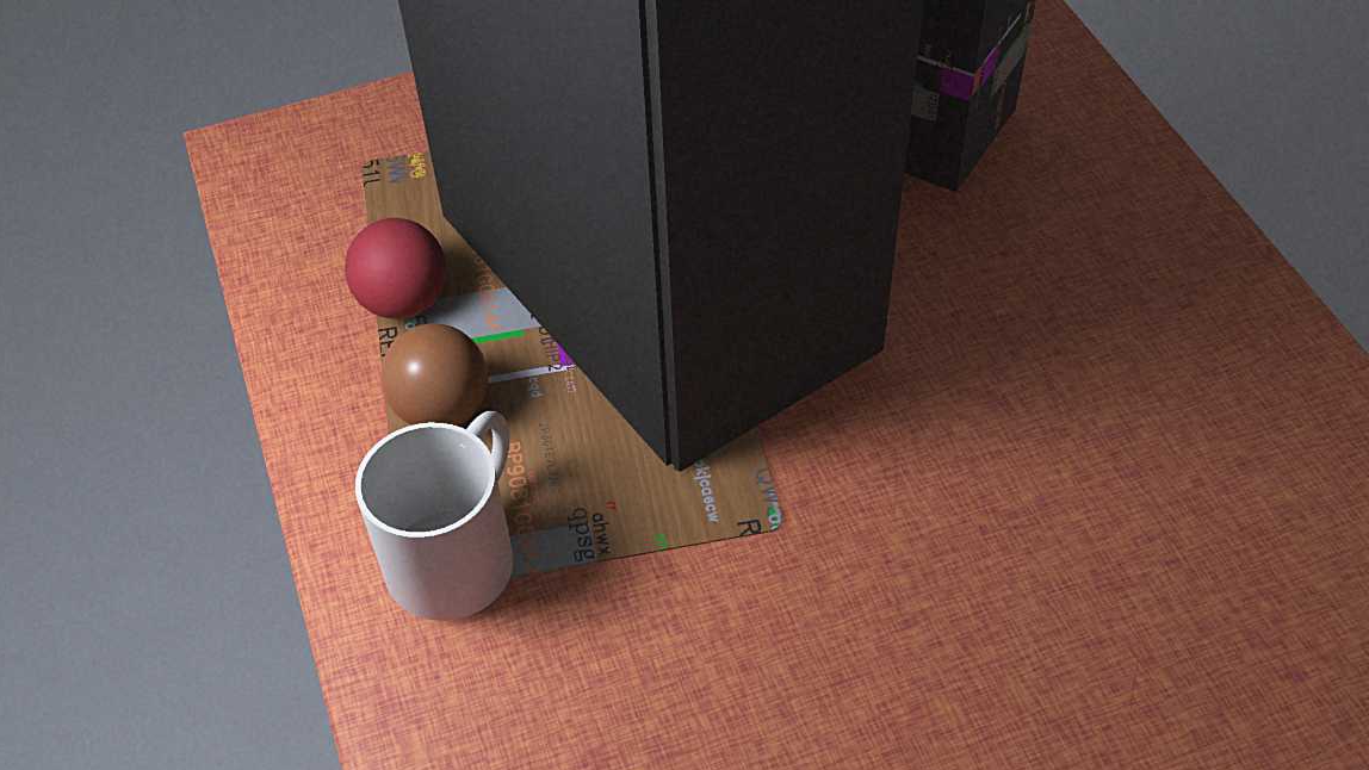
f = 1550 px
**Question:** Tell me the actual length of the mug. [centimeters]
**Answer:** 11.3 cm

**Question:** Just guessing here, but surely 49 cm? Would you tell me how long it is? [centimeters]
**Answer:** 11.3 cm

